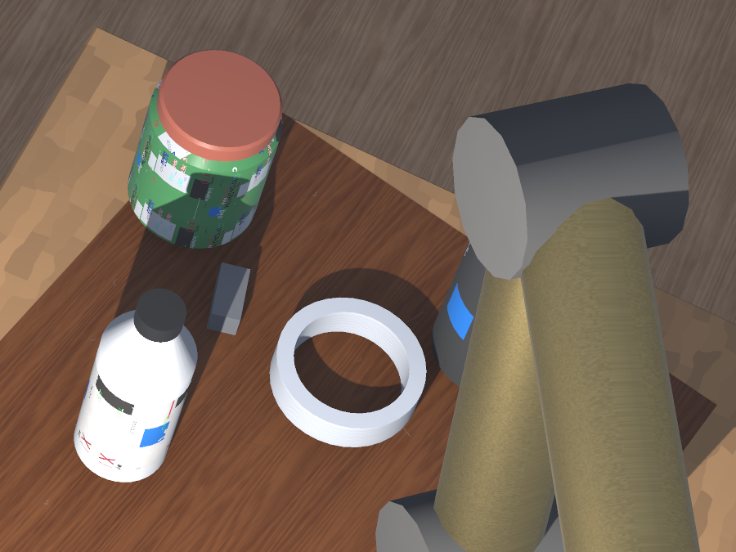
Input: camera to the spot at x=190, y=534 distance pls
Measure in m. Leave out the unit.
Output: 2.29
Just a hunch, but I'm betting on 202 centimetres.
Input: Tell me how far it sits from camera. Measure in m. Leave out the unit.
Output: 2.29
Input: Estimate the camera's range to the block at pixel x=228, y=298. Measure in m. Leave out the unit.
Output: 2.37
